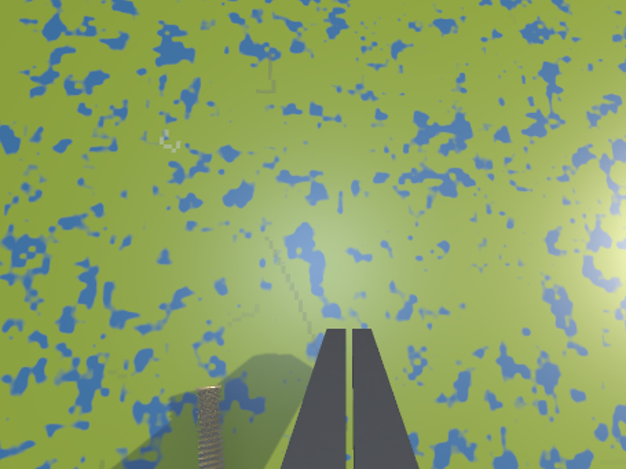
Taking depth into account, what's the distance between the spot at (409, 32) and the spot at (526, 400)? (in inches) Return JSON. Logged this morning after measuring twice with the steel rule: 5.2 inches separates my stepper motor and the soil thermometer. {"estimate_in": 2.7}
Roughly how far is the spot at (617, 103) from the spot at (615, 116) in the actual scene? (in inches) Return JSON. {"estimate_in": 0.1}
